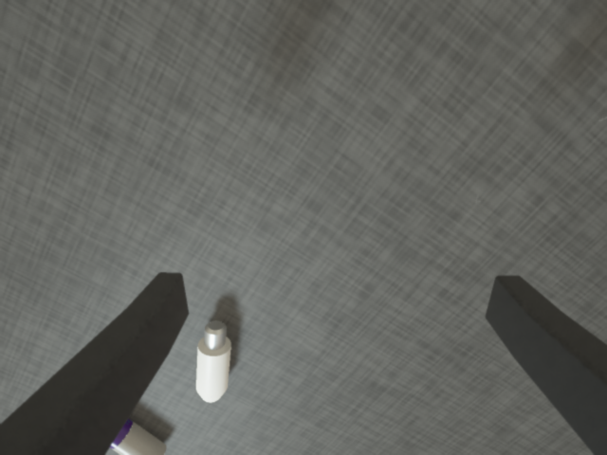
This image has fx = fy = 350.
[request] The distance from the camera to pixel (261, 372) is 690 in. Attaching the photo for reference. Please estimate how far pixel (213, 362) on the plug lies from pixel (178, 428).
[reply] 3.5 in.
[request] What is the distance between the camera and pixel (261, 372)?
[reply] About 8.8 in, going by the photo. Is 690 in a typo?
